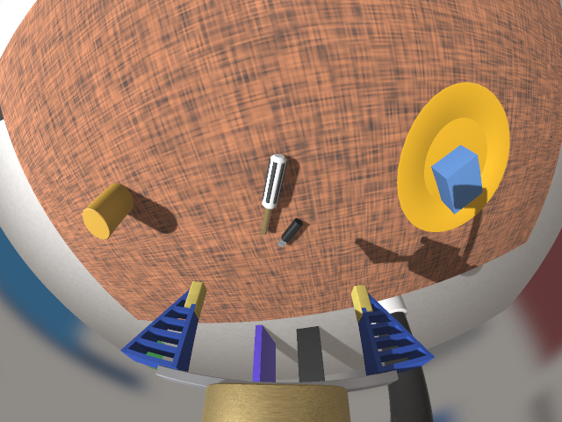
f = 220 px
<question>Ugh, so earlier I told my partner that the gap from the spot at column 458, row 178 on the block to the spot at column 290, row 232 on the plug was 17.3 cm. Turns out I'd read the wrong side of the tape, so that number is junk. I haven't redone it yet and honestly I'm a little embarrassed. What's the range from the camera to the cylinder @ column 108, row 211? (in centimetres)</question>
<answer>20.8</answer>
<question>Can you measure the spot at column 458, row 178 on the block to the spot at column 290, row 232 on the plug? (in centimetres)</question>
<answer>22.4</answer>
